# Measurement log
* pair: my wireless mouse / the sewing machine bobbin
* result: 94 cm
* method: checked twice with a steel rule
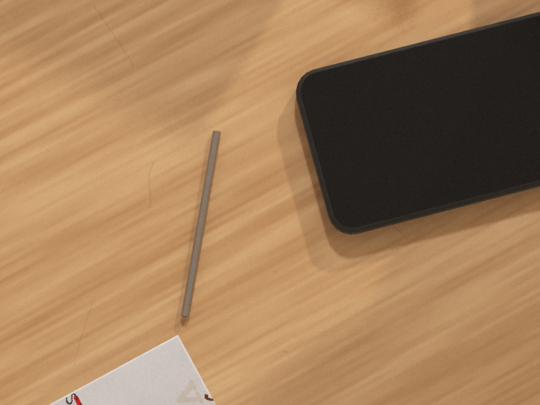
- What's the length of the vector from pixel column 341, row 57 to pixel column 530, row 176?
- 10 cm
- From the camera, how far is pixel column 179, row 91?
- 99 cm
